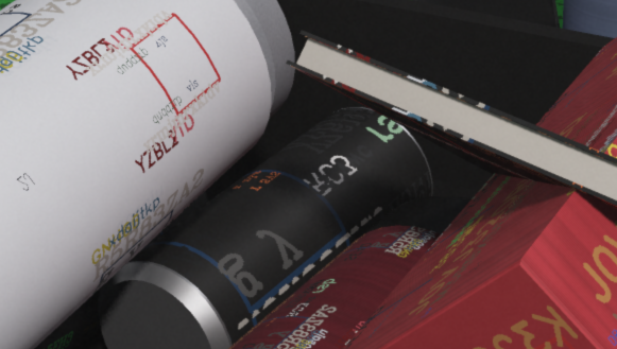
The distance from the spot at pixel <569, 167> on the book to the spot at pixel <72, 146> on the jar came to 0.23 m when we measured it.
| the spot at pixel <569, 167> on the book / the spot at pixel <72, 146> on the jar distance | 0.23 m |
